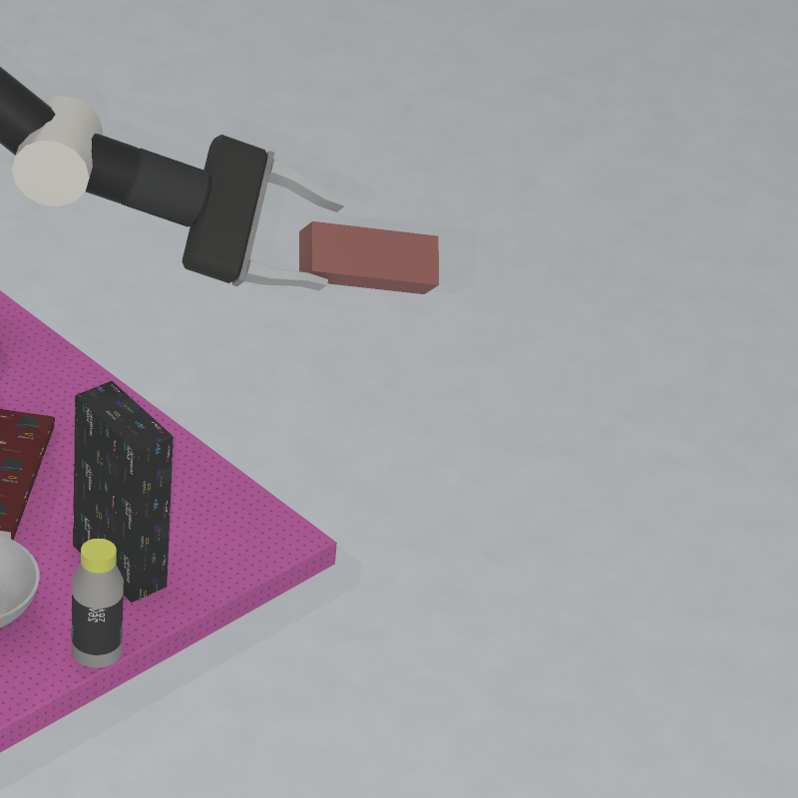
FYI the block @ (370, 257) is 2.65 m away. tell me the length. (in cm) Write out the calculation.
Distance from the camera = 265.0 cm, as given
Opposite edges: (299, 250), (438, 266)
Apparent size = sqrt((438 - 299)**2 + (266 - 250)**2) = 140 px
Focal length ~ 2810 px
True size = distance from the camera * apparent size / focal length = 265.0 * 140 / 2810 = 13.2 cm
